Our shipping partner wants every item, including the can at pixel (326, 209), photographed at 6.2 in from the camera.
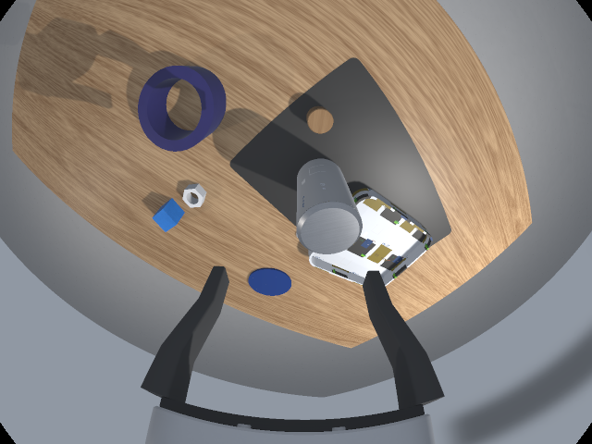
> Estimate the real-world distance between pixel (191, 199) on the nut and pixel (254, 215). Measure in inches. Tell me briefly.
Roughly 4.2 in.
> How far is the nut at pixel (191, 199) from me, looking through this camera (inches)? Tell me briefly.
Close to 12.8 in.
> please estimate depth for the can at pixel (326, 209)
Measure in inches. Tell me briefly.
The depth is 7.8 in.
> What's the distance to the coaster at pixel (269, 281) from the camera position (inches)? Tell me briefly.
I'd say 17.4 in.
